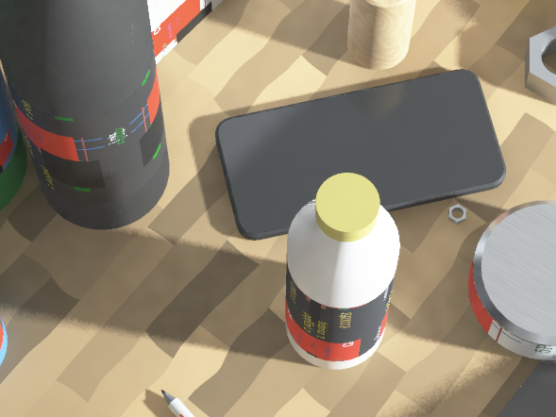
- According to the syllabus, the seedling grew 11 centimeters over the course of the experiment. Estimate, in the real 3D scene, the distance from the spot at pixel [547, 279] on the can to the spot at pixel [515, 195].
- roughly 7.4 centimeters
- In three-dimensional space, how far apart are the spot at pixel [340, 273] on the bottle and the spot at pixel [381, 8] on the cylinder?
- roughly 19.1 centimeters
